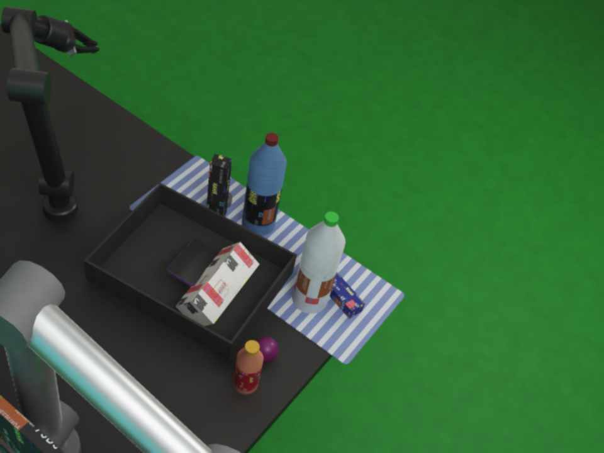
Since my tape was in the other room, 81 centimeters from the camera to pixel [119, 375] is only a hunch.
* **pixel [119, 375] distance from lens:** 111.8 centimeters.
